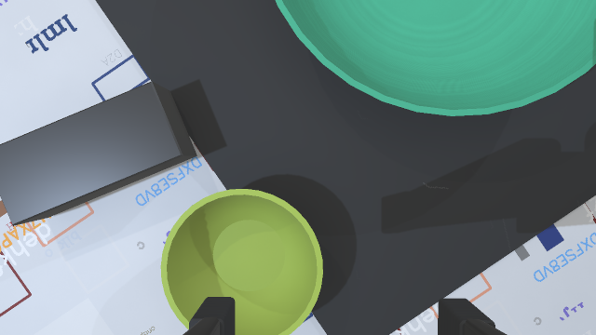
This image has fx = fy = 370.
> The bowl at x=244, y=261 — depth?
217 millimeters
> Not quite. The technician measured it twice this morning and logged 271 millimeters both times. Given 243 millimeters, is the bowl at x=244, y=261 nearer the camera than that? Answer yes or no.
no
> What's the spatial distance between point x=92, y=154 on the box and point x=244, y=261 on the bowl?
124 millimeters
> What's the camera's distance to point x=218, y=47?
272 millimeters
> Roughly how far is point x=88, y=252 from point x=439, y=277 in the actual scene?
260 millimeters
